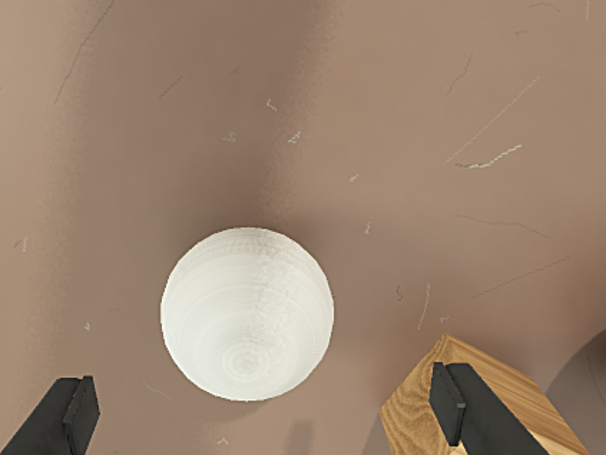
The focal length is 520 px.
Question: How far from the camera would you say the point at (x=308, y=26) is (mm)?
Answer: 167 millimeters

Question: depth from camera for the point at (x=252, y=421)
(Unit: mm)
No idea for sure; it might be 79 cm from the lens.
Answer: 223 millimeters

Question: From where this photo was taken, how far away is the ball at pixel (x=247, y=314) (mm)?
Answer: 142 millimeters

